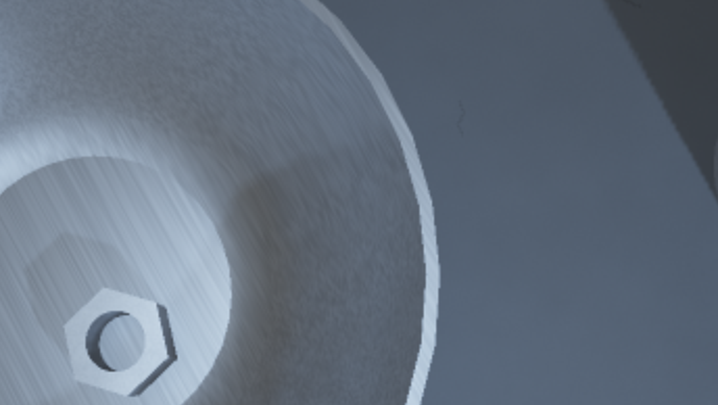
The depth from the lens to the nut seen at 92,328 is 24.9 centimetres.
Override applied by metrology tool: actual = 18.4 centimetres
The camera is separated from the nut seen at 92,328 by 18.4 centimetres.
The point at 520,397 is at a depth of 19.1 centimetres.
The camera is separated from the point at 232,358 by 19 centimetres.
